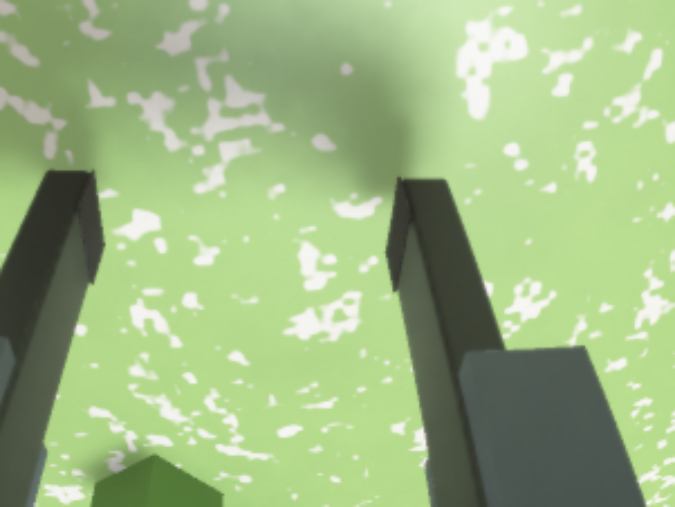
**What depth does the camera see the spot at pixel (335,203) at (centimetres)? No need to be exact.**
18

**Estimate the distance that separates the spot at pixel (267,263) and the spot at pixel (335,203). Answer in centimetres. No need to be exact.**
3

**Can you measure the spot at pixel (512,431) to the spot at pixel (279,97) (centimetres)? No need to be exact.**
10

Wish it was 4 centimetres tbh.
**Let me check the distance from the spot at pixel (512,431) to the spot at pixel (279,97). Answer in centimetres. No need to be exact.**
10

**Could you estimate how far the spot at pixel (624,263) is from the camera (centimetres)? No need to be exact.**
20

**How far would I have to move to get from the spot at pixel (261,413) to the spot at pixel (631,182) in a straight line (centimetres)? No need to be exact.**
14

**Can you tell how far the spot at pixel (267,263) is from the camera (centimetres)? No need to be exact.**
19

